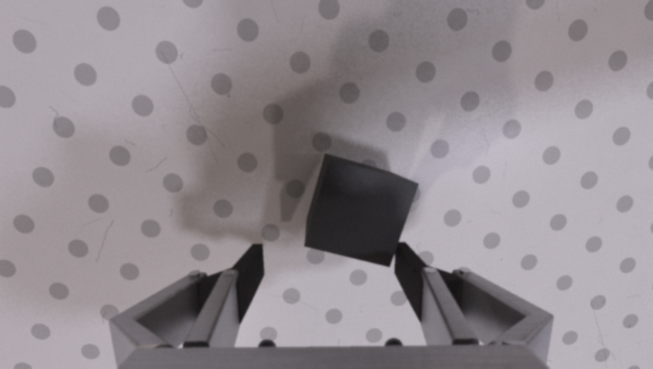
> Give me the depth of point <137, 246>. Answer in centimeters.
about 17.6 cm
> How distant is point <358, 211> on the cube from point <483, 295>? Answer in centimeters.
about 6.2 cm
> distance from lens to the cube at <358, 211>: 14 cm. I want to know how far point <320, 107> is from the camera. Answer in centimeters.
about 17.9 cm
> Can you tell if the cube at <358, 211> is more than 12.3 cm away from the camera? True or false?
true
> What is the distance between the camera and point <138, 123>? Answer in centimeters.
about 17.4 cm
